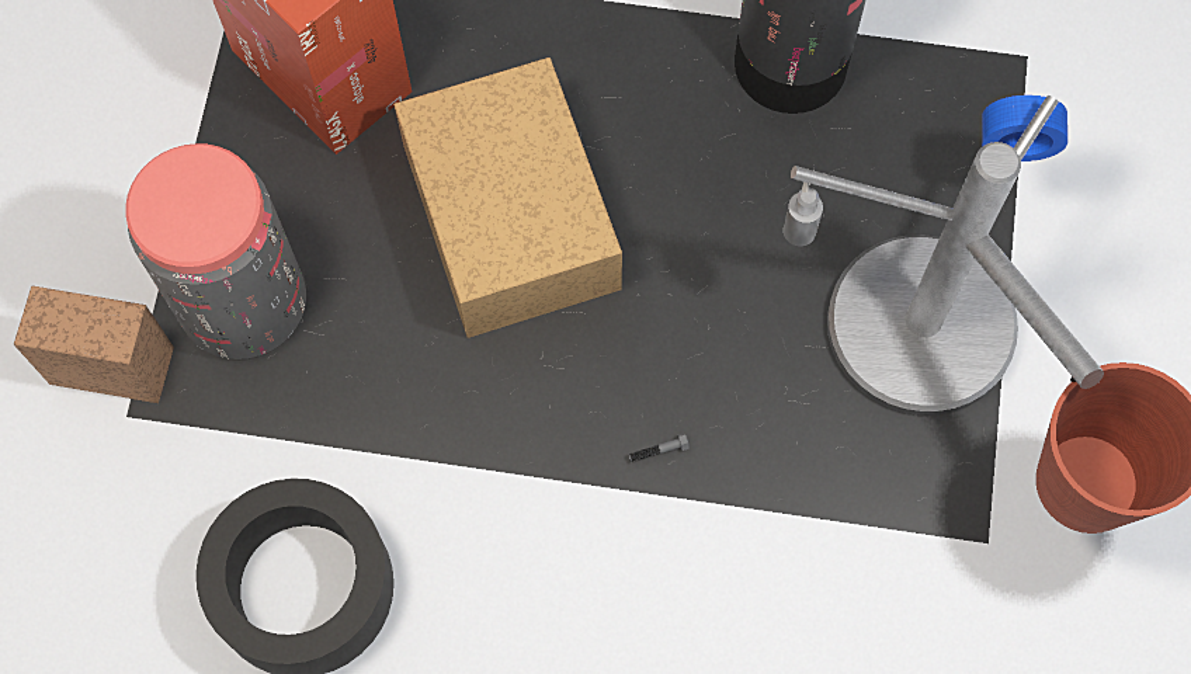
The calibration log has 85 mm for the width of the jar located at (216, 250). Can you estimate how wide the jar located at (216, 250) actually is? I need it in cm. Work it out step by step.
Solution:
Real size ≈ 8.5 cm (your figure)
So the width is 8.5 cm.
